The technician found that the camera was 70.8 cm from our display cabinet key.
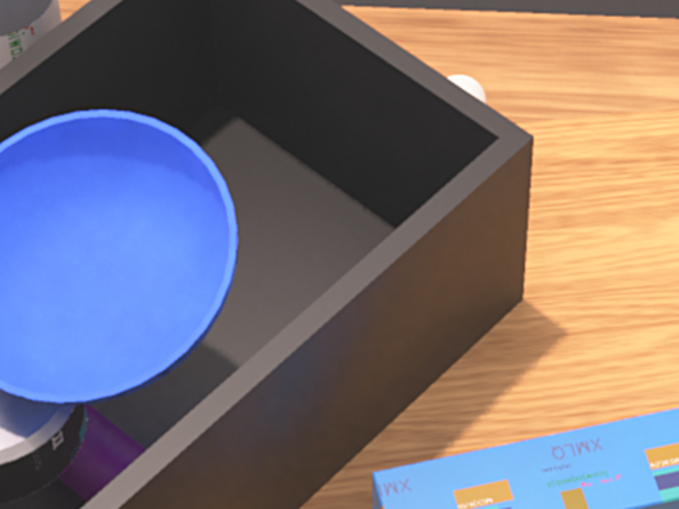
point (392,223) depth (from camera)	119.8 cm
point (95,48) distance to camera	113.8 cm
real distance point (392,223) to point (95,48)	16.8 cm
